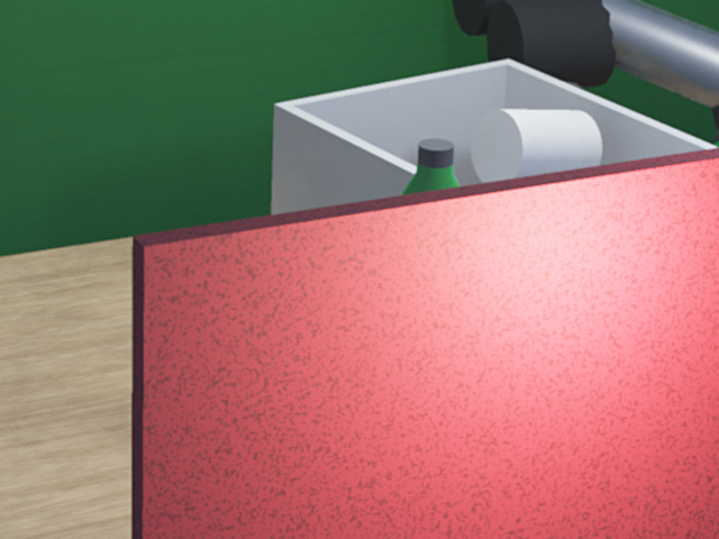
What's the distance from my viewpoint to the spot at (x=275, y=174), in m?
2.43m

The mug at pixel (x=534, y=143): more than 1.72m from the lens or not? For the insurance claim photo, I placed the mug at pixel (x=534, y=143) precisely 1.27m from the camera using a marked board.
no

